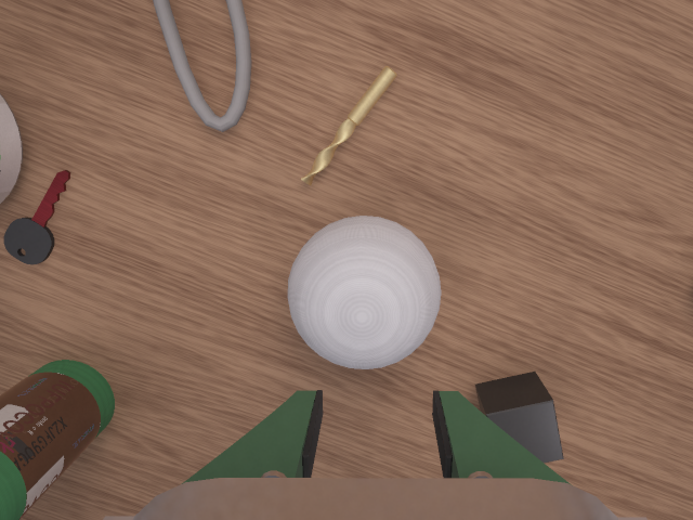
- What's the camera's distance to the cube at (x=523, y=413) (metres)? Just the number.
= 0.246
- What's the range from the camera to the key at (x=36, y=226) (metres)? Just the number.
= 0.271
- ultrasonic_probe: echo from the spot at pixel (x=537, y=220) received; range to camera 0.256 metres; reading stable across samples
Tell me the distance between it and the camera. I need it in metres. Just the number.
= 0.256
